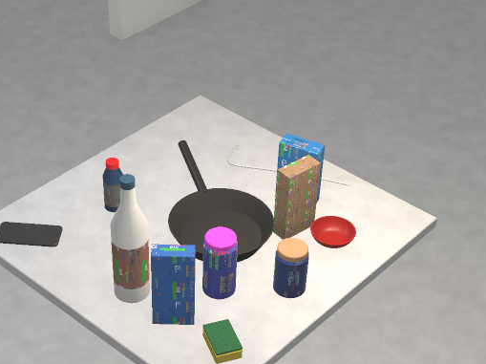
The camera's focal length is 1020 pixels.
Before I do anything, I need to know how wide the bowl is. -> The width across the bowl works out to 0.1 m.
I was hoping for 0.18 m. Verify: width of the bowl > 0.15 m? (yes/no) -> No.
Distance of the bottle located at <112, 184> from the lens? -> Along the camera's viewing axis, the bottle located at <112, 184> is 2.33 m out.
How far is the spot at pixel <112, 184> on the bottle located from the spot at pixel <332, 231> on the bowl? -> A string stretched from the spot at pixel <112, 184> on the bottle to the spot at pixel <332, 231> on the bowl would measure 0.52 m.
